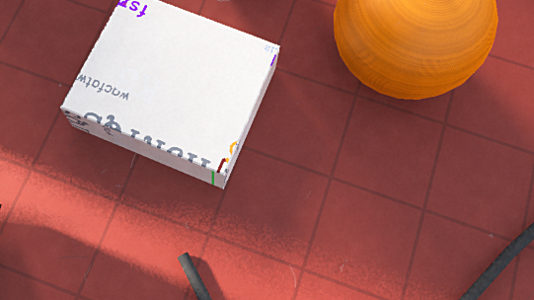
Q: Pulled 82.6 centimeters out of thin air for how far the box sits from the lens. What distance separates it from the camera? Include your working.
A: Real size: about 8.9 cm
Opposite edges: (92, 51), (252, 118)
Apparent size = sqrt((252 - 92)^2 + (118 - 51)^2) = 173 px
Focal length: about 610 px
Depth = focal length * real size / apparent size = 610 * 8.9 / 173 = 31.4 cm
